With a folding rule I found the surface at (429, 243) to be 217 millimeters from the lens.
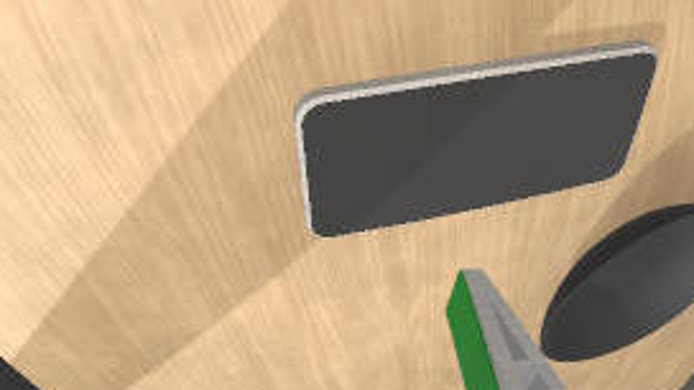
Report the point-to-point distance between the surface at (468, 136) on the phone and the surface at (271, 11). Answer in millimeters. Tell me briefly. 71 millimeters
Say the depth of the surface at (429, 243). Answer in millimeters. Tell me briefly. 217 millimeters, as you mentioned.
